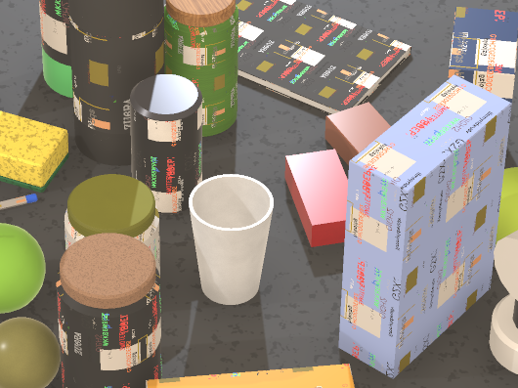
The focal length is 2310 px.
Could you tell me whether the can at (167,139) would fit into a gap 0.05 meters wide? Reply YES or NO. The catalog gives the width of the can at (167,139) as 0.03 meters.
YES
